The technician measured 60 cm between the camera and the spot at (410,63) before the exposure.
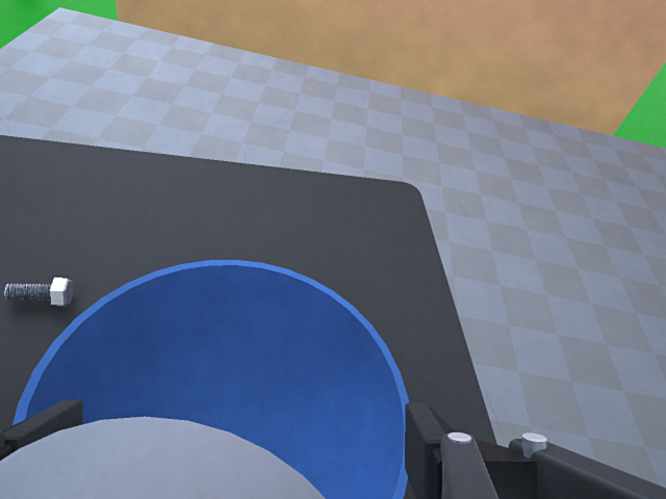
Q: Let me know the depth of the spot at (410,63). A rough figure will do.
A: 60 cm
